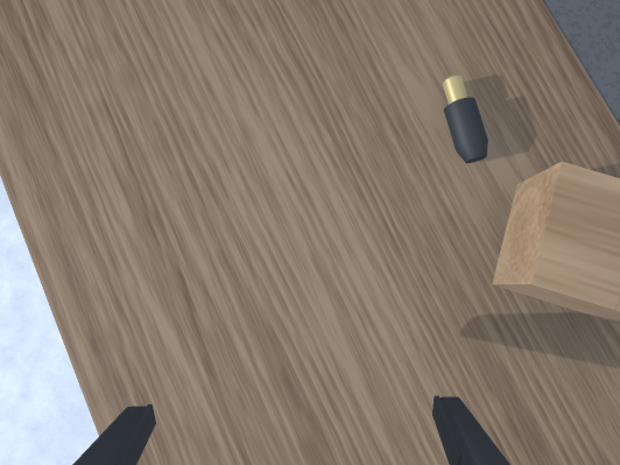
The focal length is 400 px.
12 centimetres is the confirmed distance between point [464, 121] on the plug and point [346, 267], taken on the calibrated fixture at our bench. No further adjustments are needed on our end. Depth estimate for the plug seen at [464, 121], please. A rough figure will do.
25 centimetres
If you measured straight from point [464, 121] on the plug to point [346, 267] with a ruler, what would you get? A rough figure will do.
12 centimetres
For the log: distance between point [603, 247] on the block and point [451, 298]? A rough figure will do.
9 centimetres
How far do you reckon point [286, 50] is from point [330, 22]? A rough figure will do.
4 centimetres
